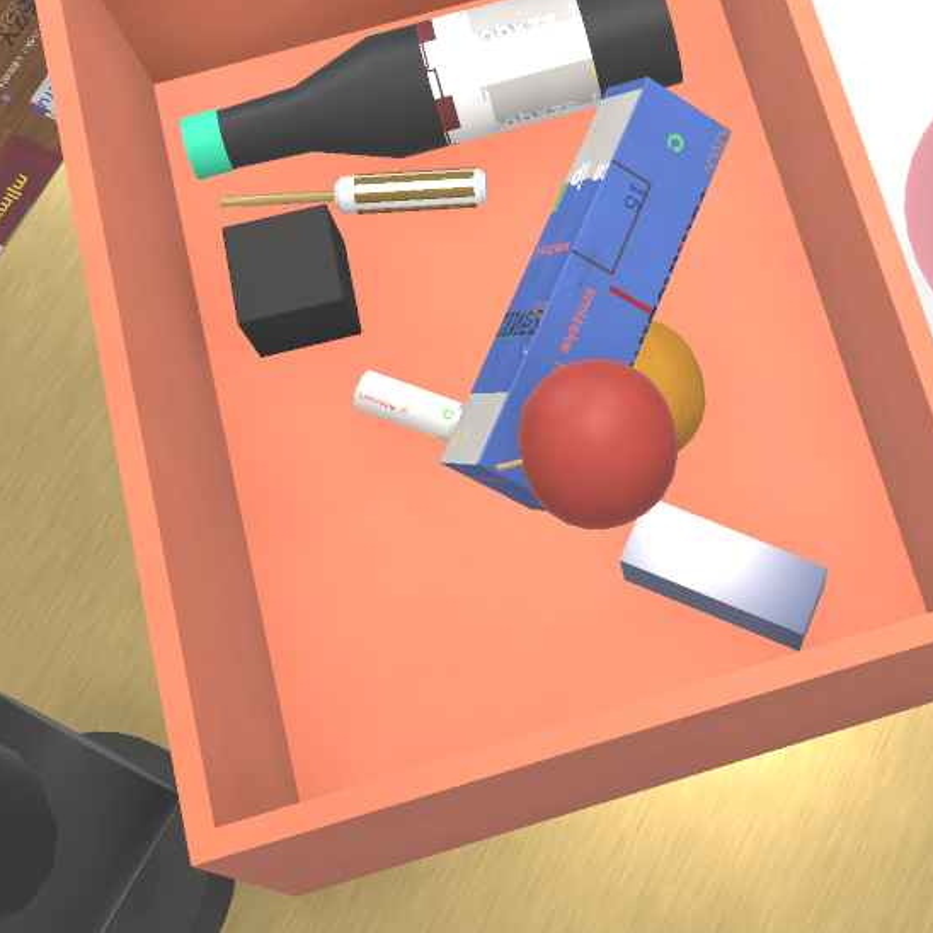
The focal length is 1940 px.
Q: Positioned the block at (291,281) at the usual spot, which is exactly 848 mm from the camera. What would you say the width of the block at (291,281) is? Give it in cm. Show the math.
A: Depth ≈ 84.8 cm (from the question)
Edges: (234, 294), (348, 267)
Size in the image = √((348 - 234)² + (294 - 267)²) = 117 px
Physical size = depth · size in the image / focal length = 84.8 · 117 / 1940 = 5.1 cm
